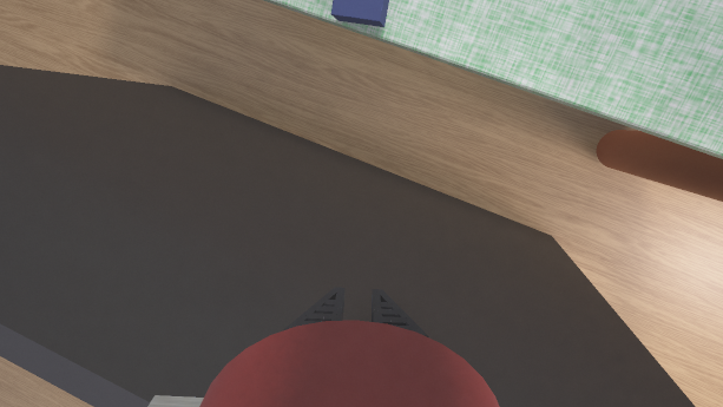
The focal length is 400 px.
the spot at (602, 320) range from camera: 21 inches
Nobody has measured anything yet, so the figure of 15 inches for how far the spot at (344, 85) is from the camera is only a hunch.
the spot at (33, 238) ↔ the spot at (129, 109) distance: 21 inches
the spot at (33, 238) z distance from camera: 11 inches
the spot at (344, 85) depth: 41 inches
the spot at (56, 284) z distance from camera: 10 inches
